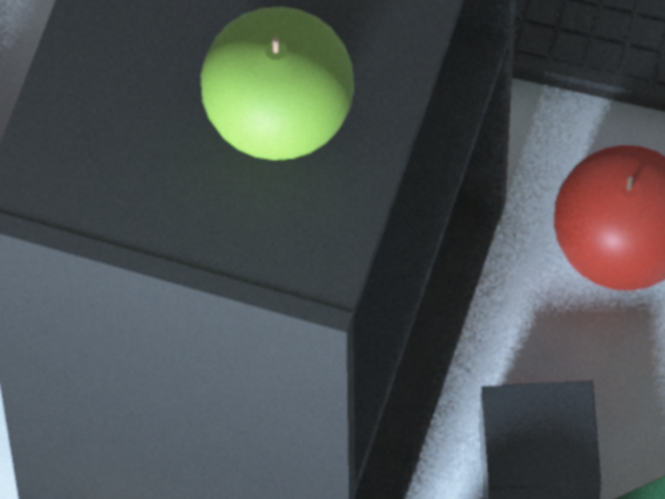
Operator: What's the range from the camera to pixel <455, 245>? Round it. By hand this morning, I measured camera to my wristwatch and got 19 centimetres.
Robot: 271 centimetres
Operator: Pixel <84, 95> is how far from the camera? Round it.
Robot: 231 centimetres
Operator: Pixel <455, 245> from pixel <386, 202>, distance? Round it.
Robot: 43 centimetres
